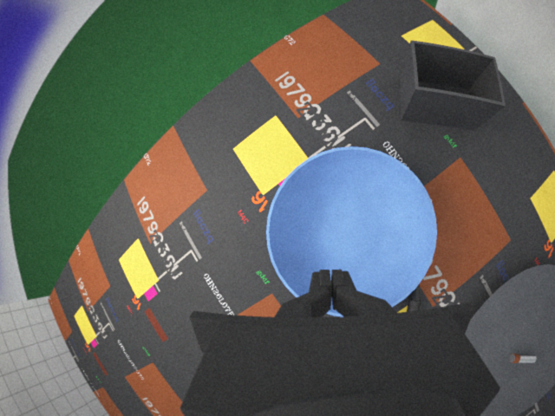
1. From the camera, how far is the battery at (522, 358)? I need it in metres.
0.183
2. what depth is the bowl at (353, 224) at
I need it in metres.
0.281
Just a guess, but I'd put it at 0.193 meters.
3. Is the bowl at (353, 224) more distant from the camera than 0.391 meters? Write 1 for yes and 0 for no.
0
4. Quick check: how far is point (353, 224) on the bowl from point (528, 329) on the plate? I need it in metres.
0.312
